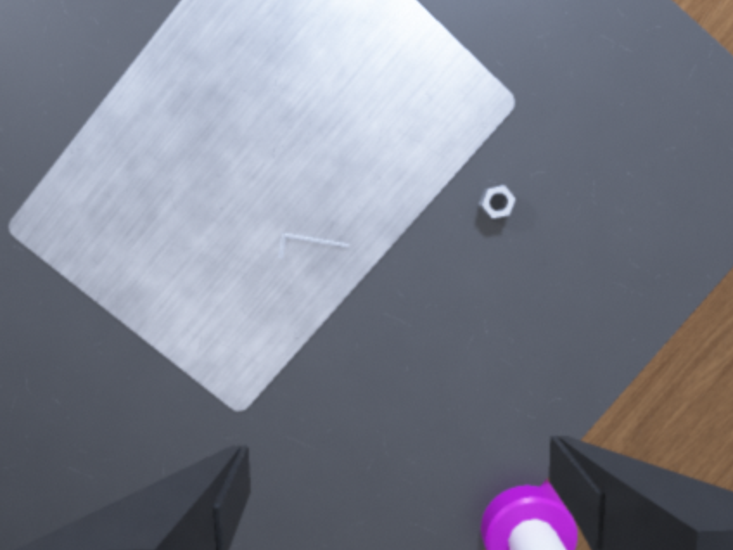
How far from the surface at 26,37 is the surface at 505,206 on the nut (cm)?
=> 43 centimetres
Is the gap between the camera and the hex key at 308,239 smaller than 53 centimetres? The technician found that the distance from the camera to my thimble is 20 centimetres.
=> Yes
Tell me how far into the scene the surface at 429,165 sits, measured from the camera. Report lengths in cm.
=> 41 centimetres
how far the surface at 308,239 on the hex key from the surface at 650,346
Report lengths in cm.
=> 34 centimetres
